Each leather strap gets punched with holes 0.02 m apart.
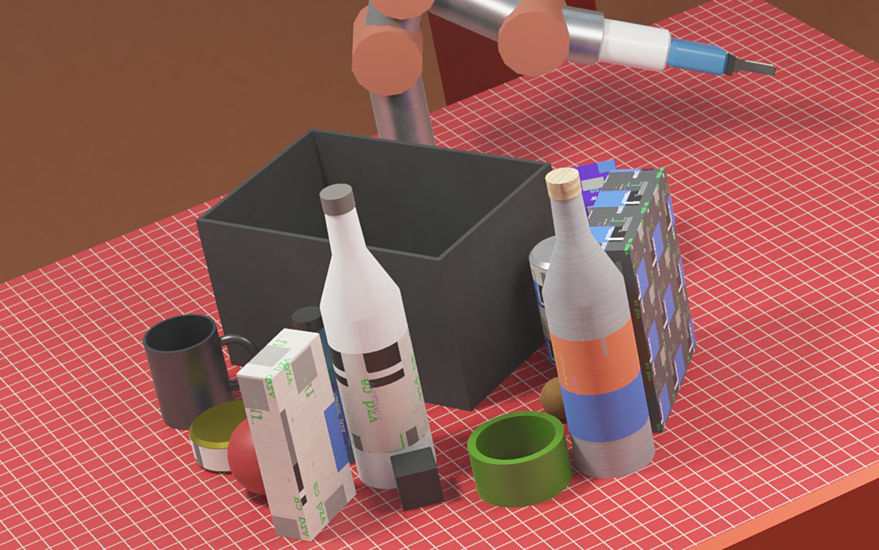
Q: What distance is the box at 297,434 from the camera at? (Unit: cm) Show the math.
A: Real span ≈ 18.9 cm
Opposite edges: (274, 338), (319, 531)
Apparent span = √((319 - 274)² + (531 - 338)²) = 198 px
Focal length ≈ 3510 px
Distance from the camera = focal length · real span / apparent span = 3510 · 18.9 / 198 = 335.0 cm
